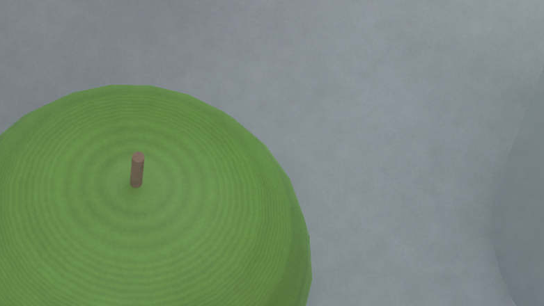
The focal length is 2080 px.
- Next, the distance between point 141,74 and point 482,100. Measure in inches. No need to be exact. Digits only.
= 3
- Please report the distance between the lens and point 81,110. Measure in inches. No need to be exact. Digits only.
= 17
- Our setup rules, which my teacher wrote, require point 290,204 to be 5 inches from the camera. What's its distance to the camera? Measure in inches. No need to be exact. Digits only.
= 17
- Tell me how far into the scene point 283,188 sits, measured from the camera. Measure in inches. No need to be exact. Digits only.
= 17
